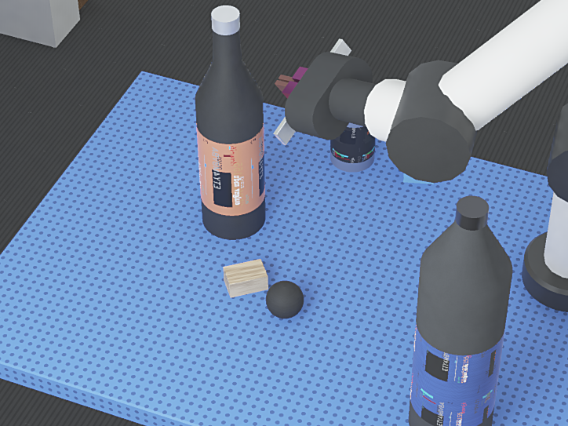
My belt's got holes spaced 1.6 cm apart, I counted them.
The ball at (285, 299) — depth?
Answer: 169 cm
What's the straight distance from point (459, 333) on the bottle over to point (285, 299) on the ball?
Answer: 29 cm
